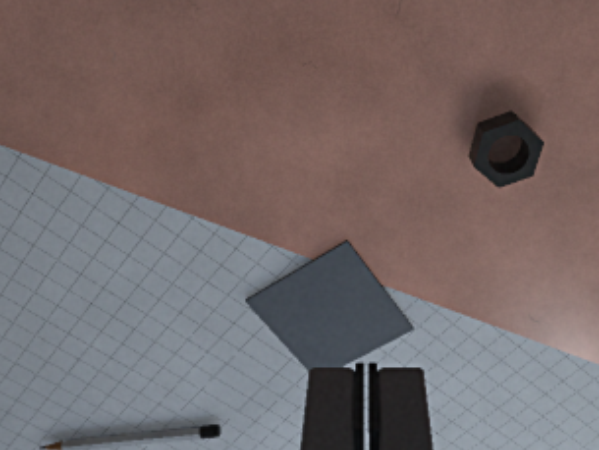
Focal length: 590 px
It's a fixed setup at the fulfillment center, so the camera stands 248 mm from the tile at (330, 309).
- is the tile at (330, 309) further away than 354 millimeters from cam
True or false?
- false
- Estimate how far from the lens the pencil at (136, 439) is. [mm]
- 287 millimeters
